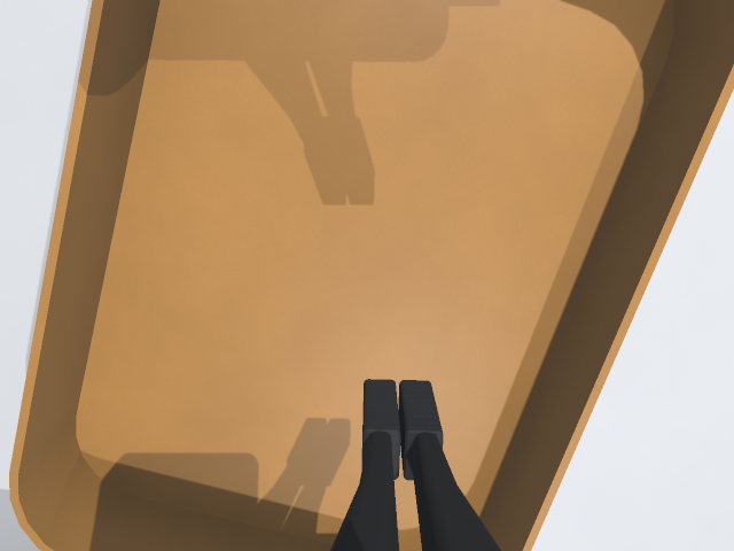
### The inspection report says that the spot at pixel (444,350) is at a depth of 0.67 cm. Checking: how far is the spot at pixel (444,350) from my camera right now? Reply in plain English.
0.67 cm can't be right. It looks like about 25.9 cm.

